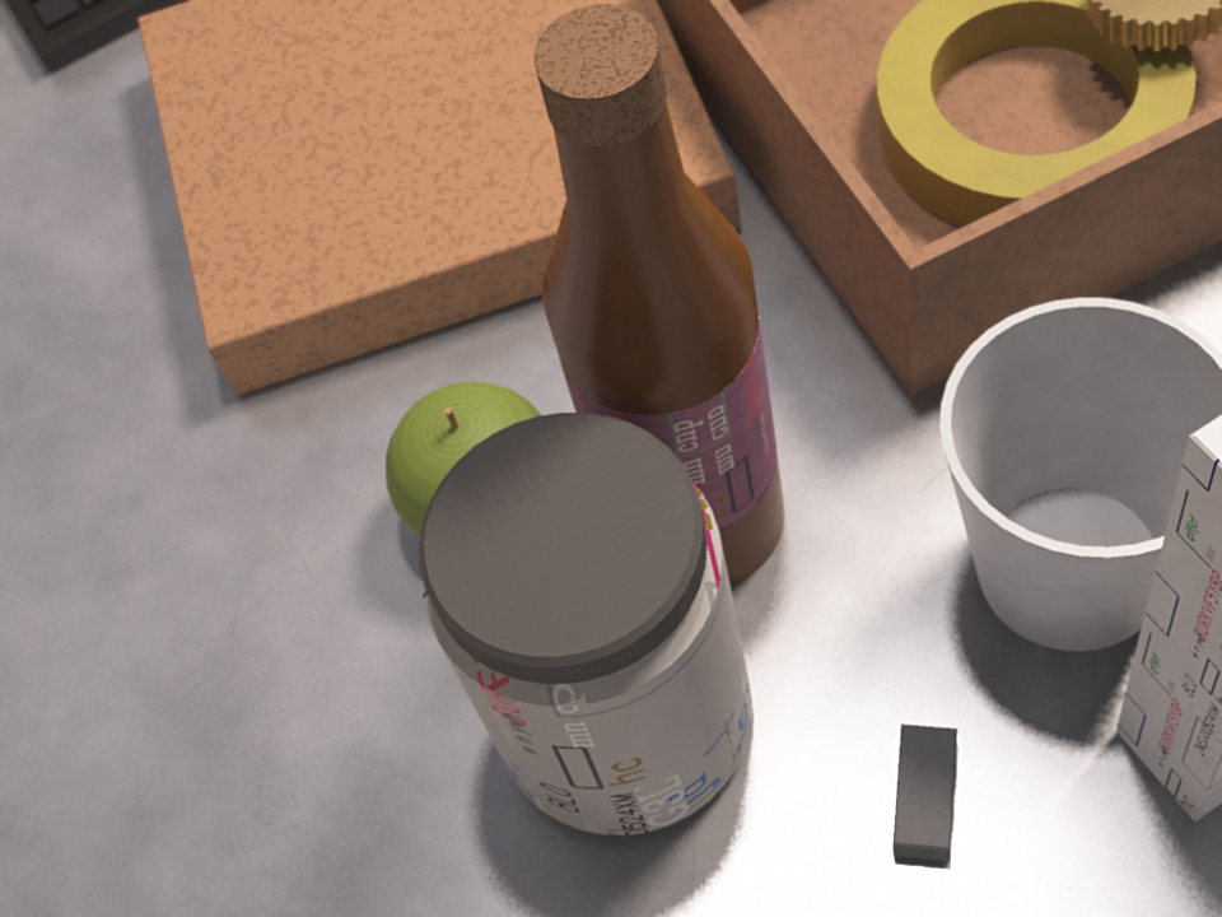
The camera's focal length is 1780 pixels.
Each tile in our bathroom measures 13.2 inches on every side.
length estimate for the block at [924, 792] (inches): 1.6
